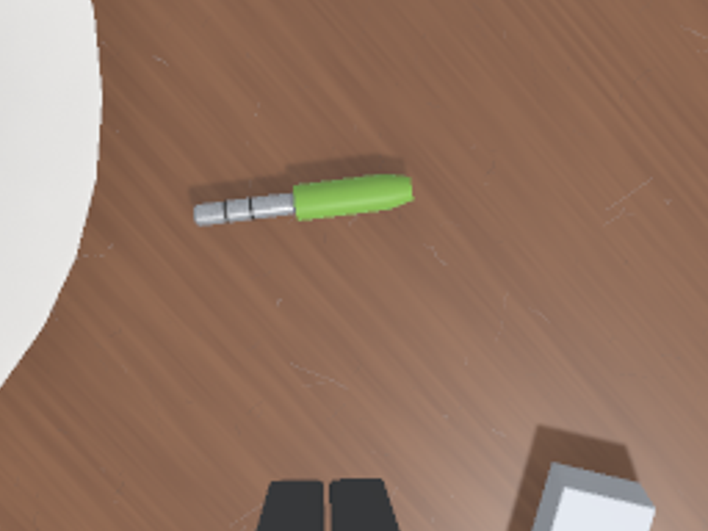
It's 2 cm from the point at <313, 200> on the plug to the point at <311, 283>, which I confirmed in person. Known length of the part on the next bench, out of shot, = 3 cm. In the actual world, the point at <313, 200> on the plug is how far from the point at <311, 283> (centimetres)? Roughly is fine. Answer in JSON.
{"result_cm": 2}
